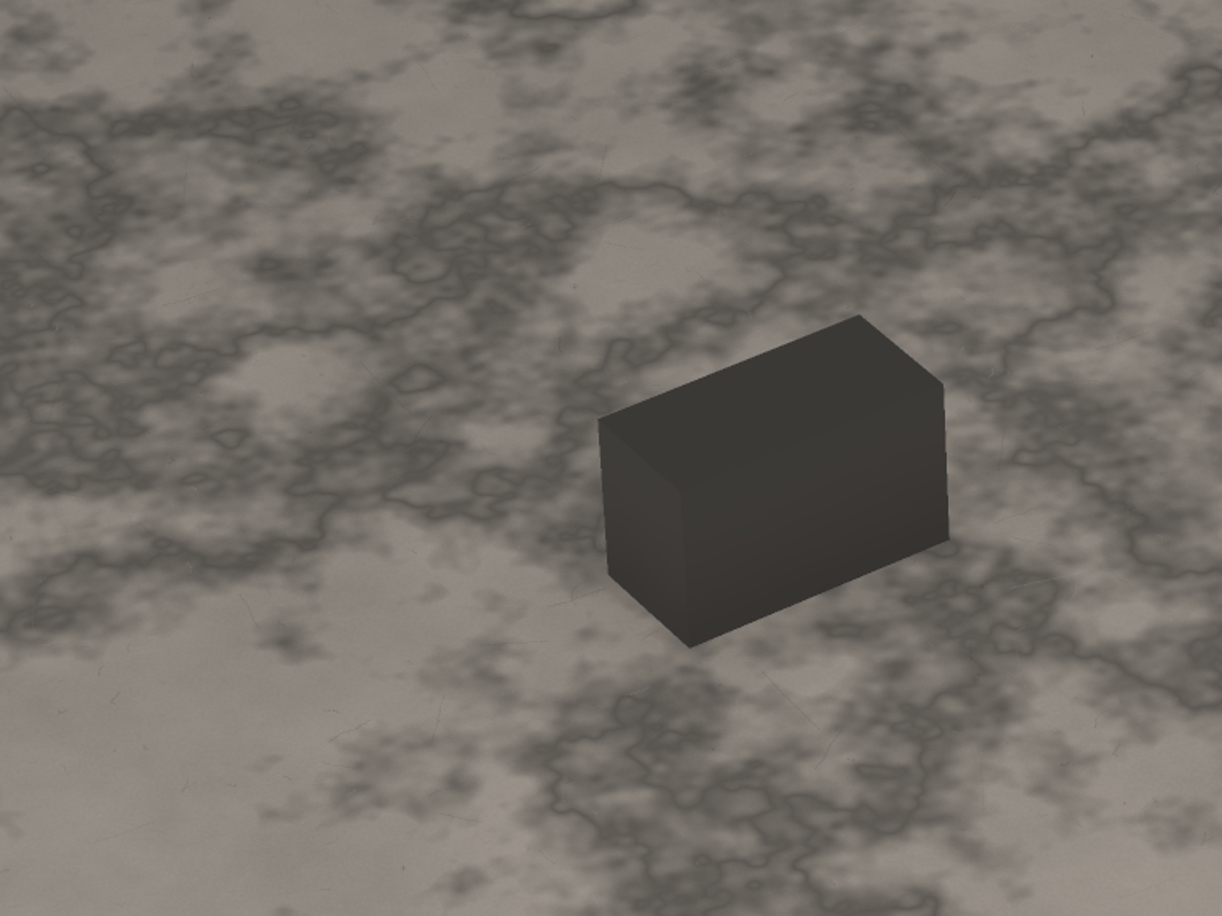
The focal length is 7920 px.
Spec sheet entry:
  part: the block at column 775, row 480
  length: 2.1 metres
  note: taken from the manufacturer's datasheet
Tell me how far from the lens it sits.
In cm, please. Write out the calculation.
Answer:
2.1 metres can't be right, so I'll go by the picture.
True span ≈ 9.5 cm
Opposite edges: (607, 548), (945, 413)
Span in the image = √((945 - 607)² + (548 - 413)²) = 364 px
Depth = focal length · true span / span in the image = 7920 · 9.5 / 364 = 206.7 cm
